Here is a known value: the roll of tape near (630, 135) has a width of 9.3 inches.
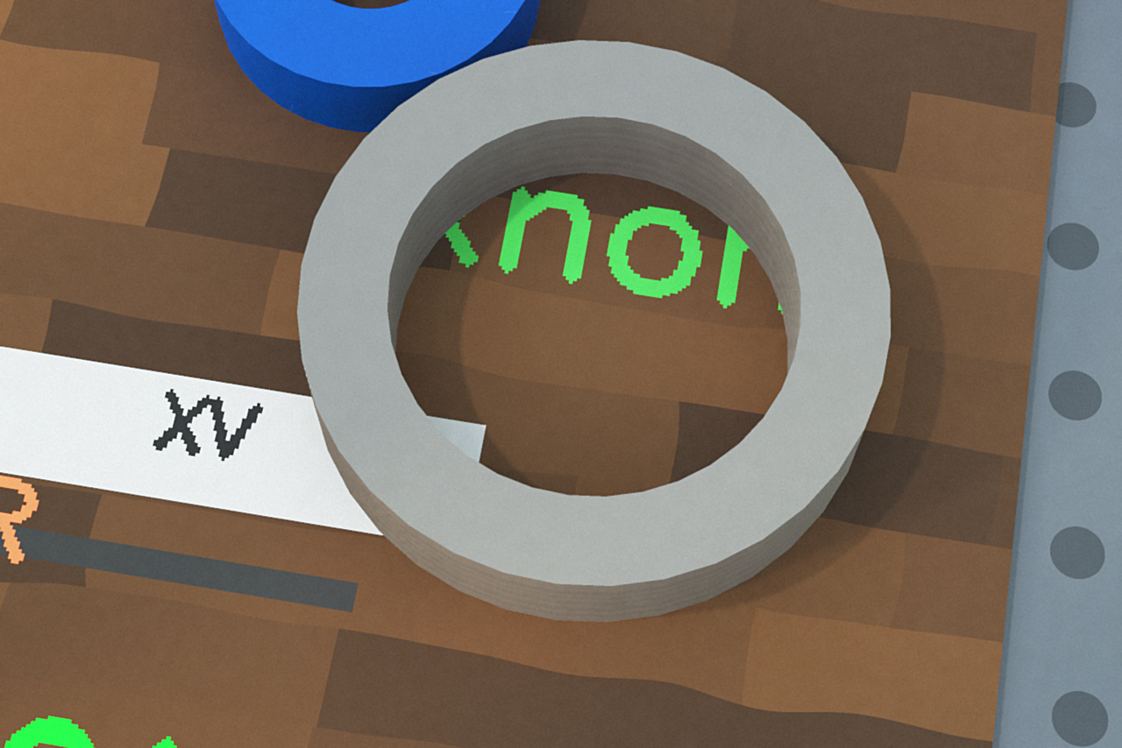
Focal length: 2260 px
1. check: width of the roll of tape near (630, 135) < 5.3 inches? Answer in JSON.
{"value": false}
